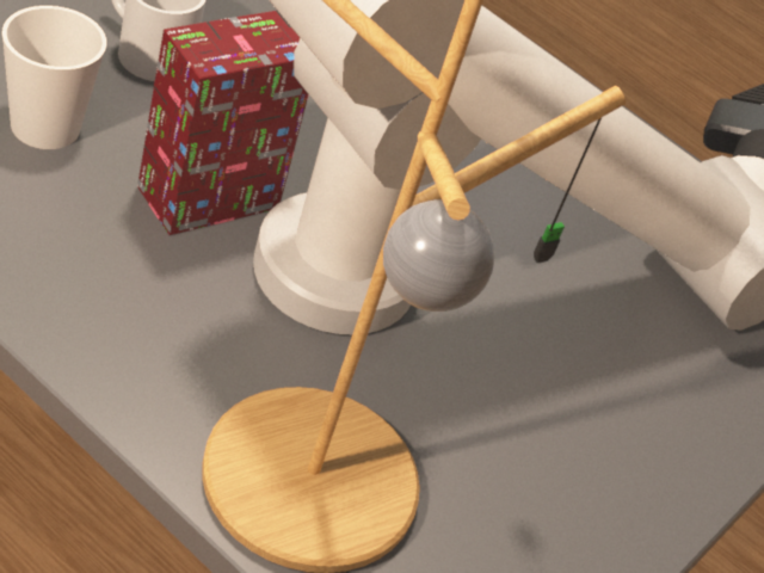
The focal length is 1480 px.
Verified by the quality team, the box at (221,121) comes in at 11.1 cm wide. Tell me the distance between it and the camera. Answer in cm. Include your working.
Actual size = 11.1 cm (from the question)
Endpoints: (149, 110), (298, 135)
Size in pixels = sqrt((298 - 149)^2 + (135 - 110)^2) = 151 px
Distance = focal length * actual size / size in pixels = 1480 * 11.1 / 151 = 108.8 cm
